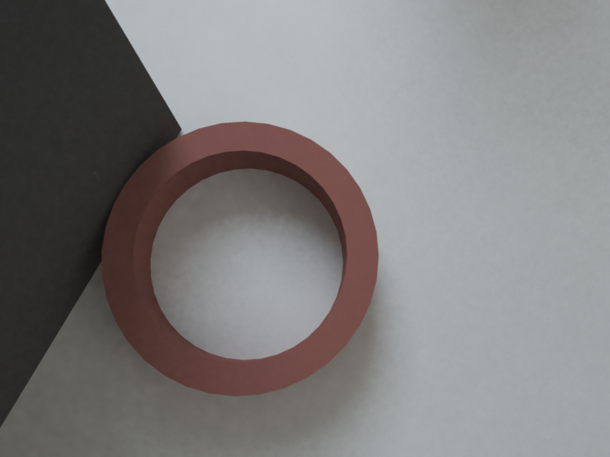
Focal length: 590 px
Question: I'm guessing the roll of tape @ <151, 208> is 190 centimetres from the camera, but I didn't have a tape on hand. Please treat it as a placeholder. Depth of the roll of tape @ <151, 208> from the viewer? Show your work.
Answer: Real size ~ 9.8 cm
Edge pixels: (141, 356), (338, 160)
Size in pixels = sqrt((338 - 141)**2 + (356 - 160)**2) = 278 px
Distance from the camera = focal length * real size / size in pixels = 590 * 9.8 / 278 = 20.8 cm
